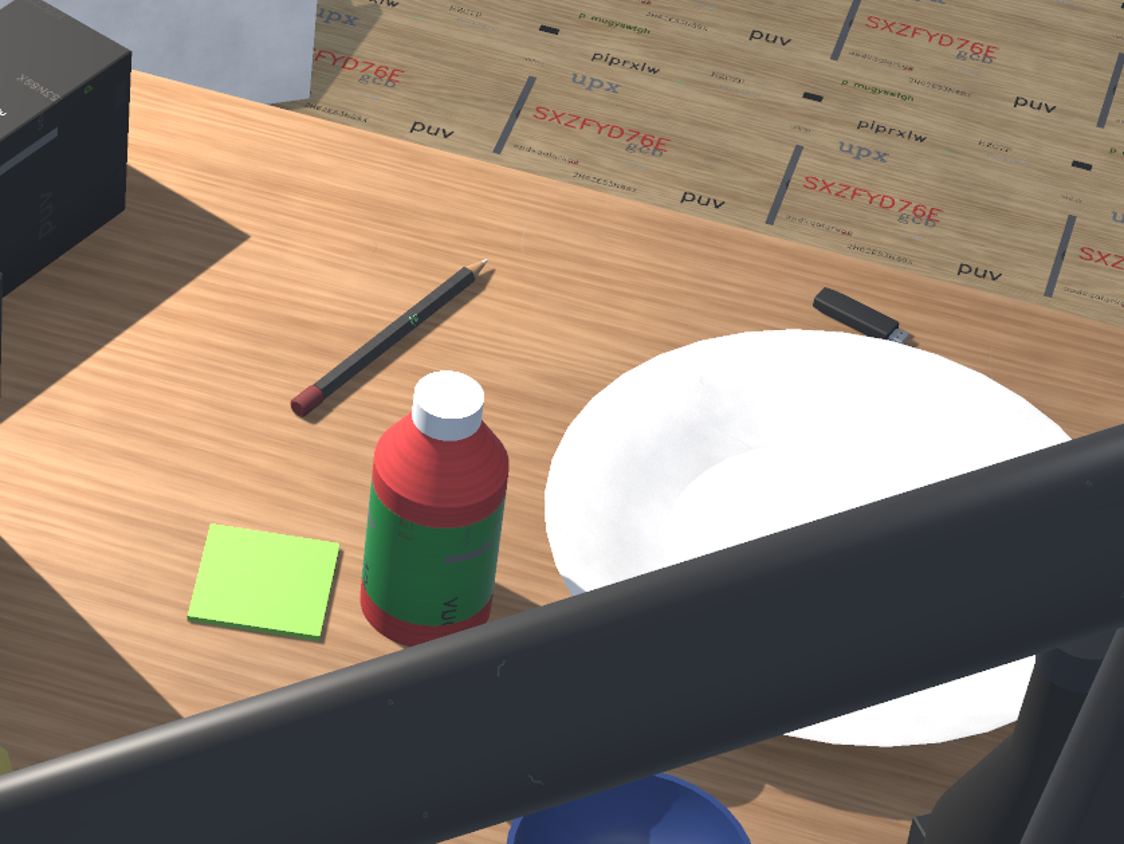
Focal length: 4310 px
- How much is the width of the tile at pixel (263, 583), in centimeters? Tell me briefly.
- Around 6 cm across.
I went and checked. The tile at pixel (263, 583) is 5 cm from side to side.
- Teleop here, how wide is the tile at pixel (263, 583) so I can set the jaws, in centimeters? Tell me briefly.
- 5 cm, as you mentioned.
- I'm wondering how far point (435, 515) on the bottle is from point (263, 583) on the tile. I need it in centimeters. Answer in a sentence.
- I get 9 cm.
